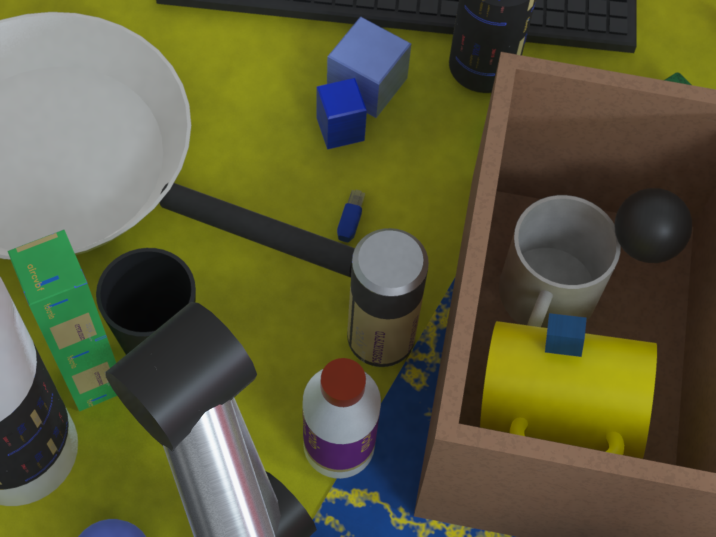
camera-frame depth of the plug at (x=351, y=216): 99 centimetres
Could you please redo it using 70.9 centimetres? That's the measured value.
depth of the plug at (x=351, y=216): 70.9 centimetres
